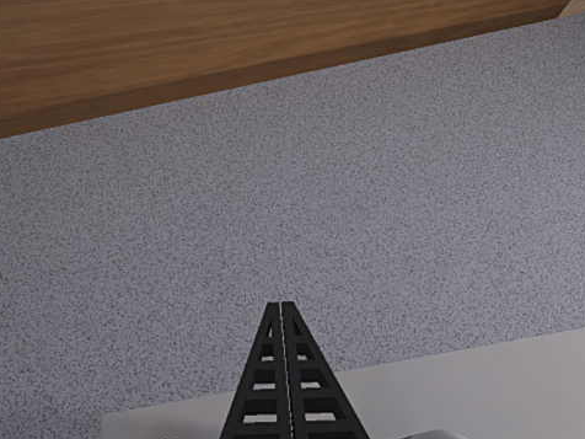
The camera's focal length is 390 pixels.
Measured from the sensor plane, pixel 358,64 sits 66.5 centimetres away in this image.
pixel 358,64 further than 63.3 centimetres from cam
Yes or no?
Yes.
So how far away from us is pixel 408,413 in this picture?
Approximately 35.5 centimetres.
